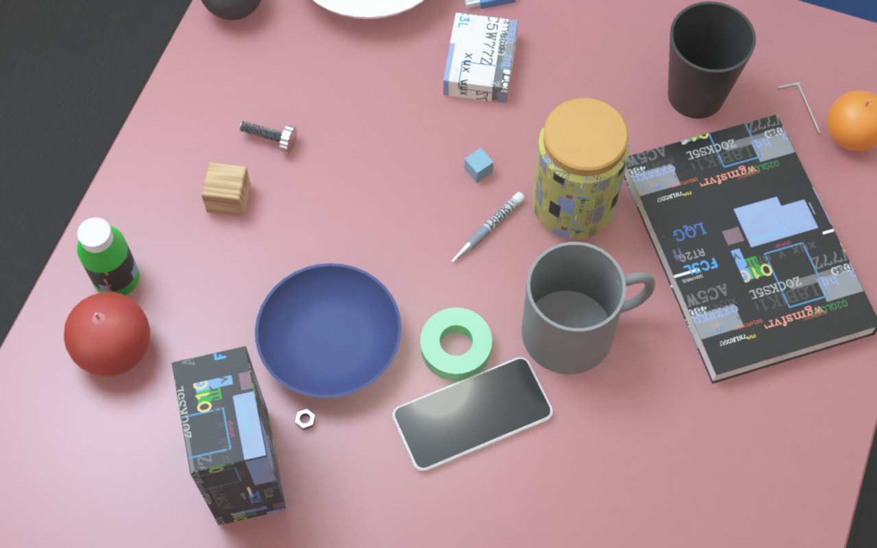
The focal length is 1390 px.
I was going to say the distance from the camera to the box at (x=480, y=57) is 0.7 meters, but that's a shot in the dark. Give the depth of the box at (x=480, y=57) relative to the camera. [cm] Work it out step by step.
Physical size ≈ 6.8 cm
Edge pixels: (448, 52), (512, 62)
Apparent size = √((512 - 448)² + (62 - 52)²) = 65 px
Depth = focal length × physical size / apparent size = 1390 × 6.8 / 65 = 145.4 cm
